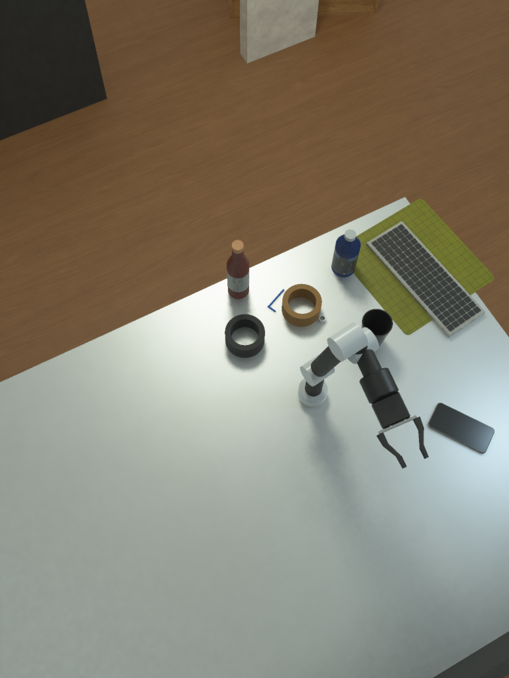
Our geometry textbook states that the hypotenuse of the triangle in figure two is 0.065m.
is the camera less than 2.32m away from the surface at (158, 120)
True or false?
false

